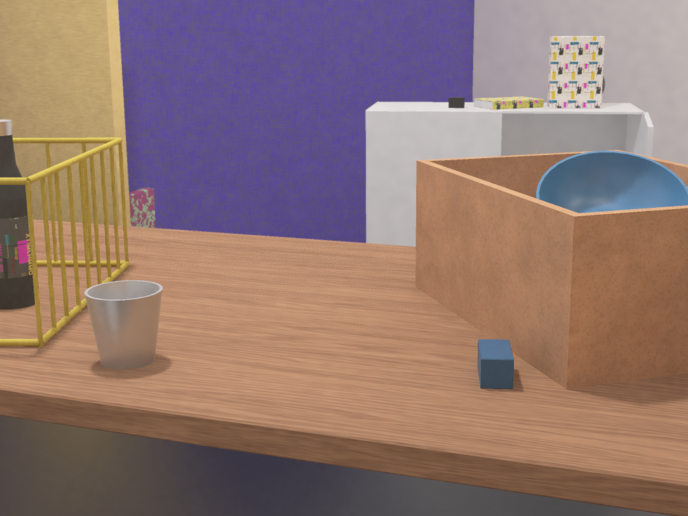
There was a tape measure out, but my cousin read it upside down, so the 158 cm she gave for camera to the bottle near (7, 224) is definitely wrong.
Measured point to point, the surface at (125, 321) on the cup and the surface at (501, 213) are 41 cm apart.
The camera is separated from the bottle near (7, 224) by 122 cm.
